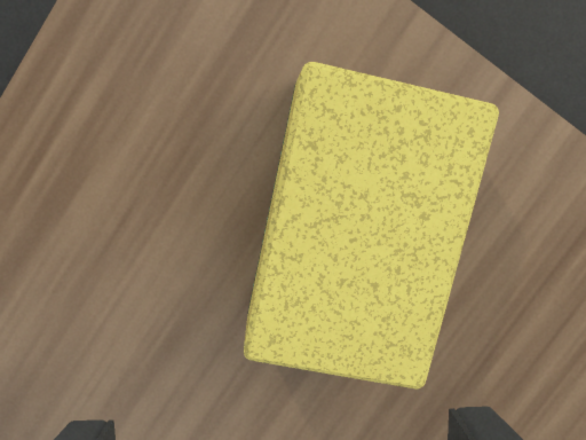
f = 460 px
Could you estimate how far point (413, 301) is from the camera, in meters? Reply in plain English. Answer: 0.154 meters, roughly.
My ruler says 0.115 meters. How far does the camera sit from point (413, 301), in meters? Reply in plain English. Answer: That's given as 0.115 meters.
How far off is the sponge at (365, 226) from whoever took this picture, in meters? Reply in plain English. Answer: The depth is 0.111 meters.
